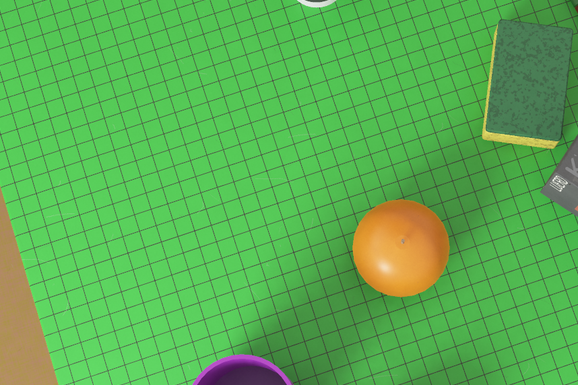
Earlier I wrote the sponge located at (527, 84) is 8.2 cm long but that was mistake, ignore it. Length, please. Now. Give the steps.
Distance ≈ 118.9 cm
Endpoints: (520, 144), (535, 24)
Size in the image = √((535 - 520)² + (144 - 24)²) = 121 px
Focal length ≈ 1500 px
True size = distance × size in the image / focal length = 118.9 × 121 / 1500 = 9.6 cm
